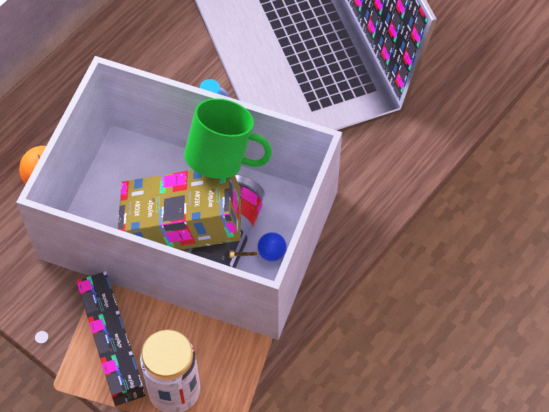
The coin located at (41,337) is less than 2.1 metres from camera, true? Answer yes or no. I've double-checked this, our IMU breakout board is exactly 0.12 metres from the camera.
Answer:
yes
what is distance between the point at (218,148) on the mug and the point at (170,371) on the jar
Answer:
roughly 0.3 metres
